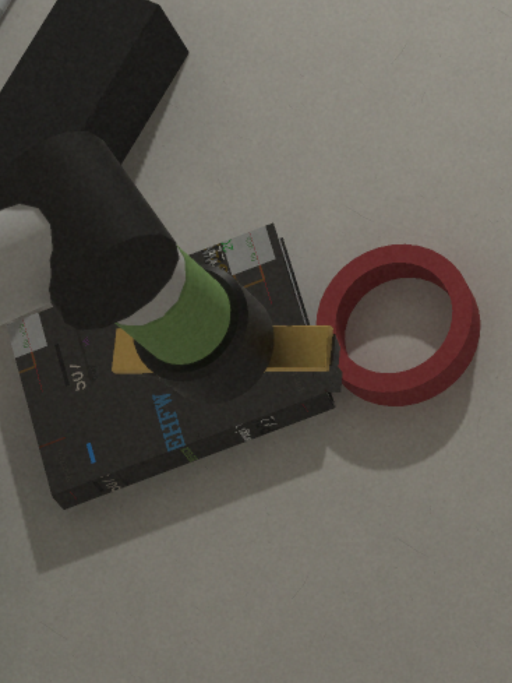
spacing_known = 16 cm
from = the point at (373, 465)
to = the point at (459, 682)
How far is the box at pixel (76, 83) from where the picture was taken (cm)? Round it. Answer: 244
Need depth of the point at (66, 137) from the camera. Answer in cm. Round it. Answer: 177
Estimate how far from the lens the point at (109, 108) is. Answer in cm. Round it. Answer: 245
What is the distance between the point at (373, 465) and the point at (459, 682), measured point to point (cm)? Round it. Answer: 16
